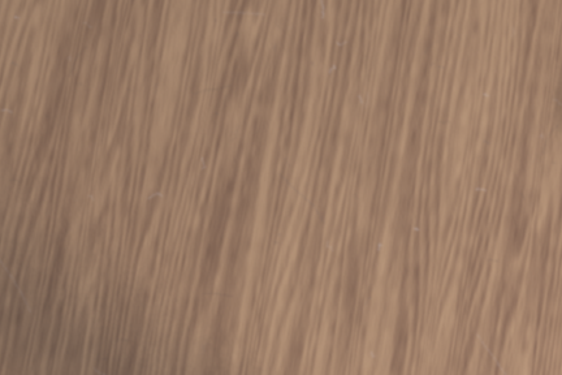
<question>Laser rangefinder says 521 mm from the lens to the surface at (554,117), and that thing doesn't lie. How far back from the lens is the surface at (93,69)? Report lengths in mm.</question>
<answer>519 mm.</answer>
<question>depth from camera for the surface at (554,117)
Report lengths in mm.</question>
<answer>521 mm.</answer>
